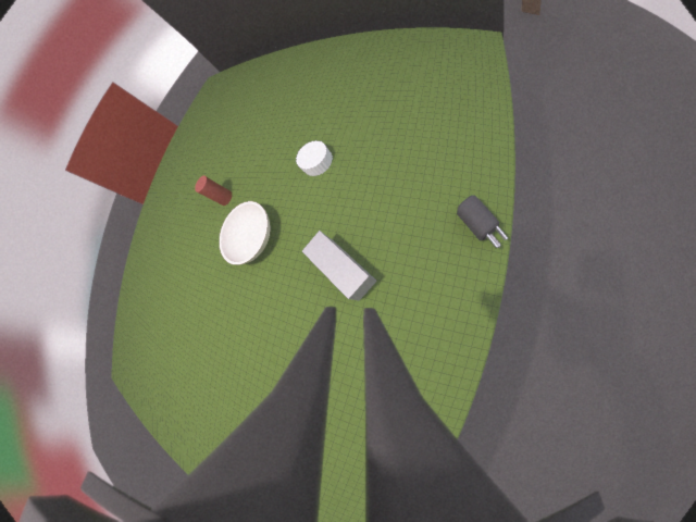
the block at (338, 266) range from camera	10 inches.
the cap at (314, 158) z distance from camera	12.2 inches.
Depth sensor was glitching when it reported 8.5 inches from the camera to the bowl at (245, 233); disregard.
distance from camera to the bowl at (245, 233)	13.6 inches.
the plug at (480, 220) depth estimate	8.6 inches.
